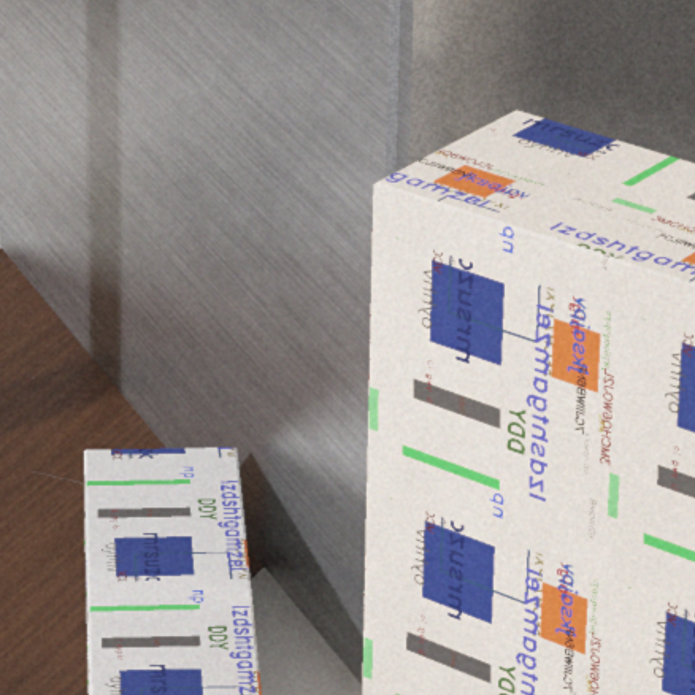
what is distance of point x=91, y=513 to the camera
About 121.2 centimeters from the camera.

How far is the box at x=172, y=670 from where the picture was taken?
112.9 centimeters.

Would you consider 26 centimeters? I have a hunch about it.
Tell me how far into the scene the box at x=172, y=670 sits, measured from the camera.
It's roughly 112.9 centimeters from the lens.

